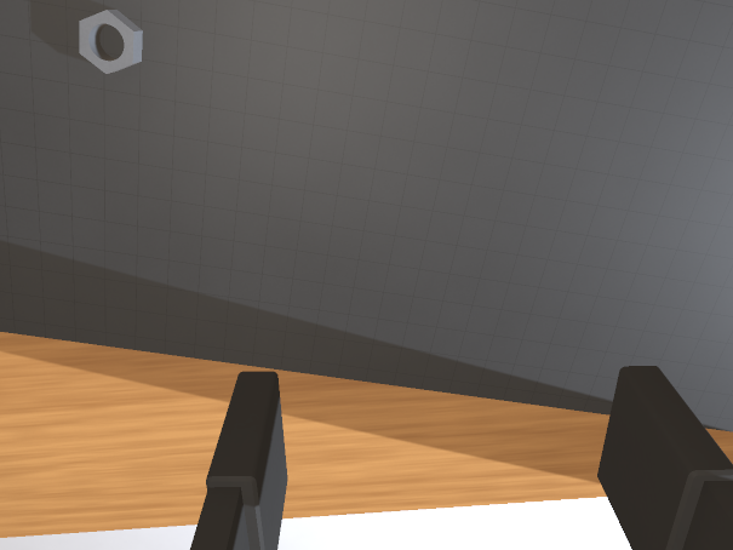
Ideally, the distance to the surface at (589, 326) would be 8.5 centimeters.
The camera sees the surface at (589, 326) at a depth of 23.3 centimeters.
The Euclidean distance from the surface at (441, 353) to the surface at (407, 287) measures 3.2 centimeters.
